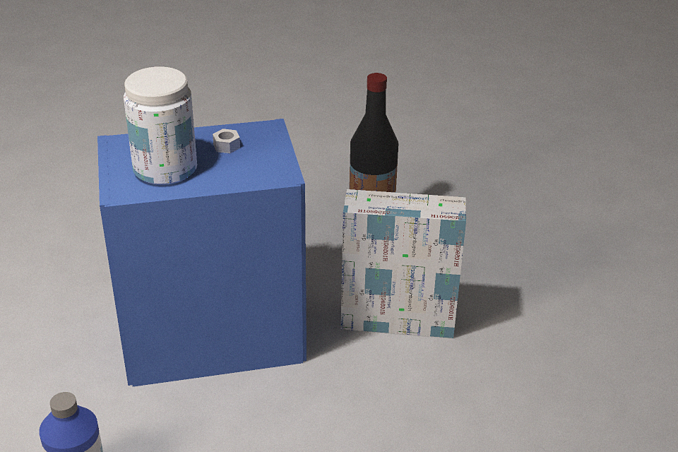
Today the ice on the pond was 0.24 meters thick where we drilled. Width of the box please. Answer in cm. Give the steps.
Distance: about 139.8 cm
Edges: (341, 259), (460, 267)
Span in pixels = sqrt((460 - 341)^2 + (267 - 259)^2) = 119 px
Focal length: about 990 px
Actual span = distance * span in pixels / focal length = 139.8 * 119 / 990 = 16.8 cm
